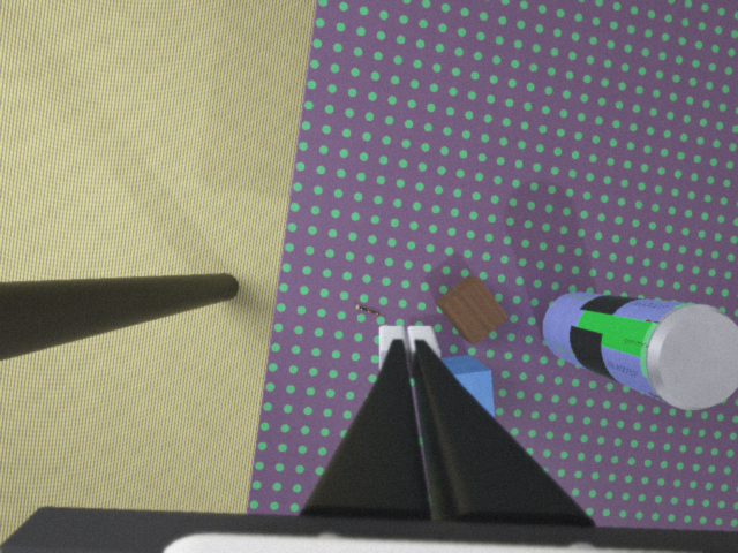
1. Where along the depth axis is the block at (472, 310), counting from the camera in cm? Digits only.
26.3
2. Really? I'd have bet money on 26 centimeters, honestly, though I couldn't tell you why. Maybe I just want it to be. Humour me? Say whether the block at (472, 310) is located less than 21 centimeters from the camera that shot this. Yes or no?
No
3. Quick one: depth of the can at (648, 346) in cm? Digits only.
18.9
